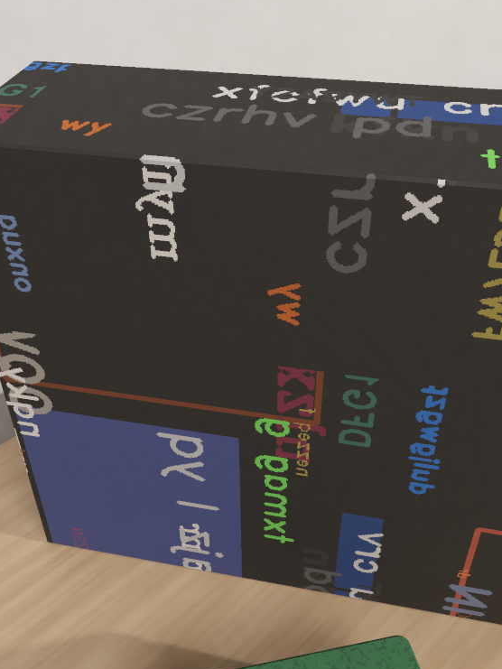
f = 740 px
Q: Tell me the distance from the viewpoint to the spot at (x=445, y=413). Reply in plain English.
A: Roughly 202 mm.
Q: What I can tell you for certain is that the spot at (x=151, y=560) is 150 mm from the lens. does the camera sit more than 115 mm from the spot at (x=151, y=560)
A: Yes
